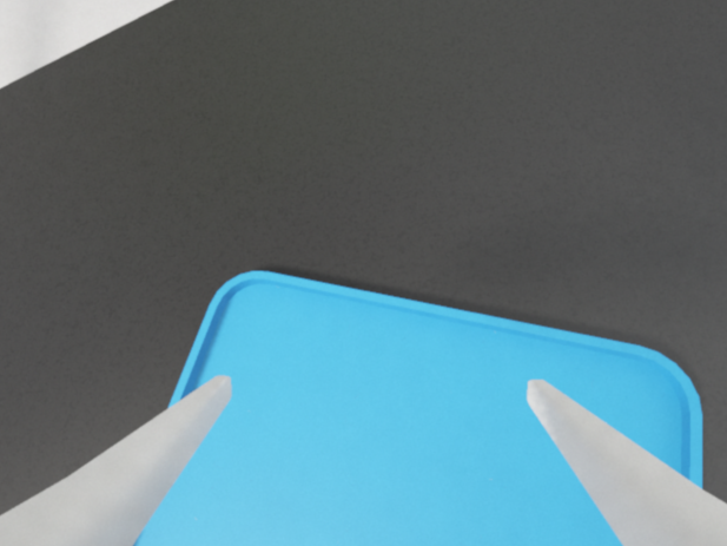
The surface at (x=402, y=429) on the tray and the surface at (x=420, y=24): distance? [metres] roughly 0.318 m
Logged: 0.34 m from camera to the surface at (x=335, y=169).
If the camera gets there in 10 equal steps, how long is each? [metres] 0.034 m
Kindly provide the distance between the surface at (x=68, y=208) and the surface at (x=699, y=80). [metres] roughly 0.481 m
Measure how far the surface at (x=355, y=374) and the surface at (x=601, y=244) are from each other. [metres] roughly 0.173 m
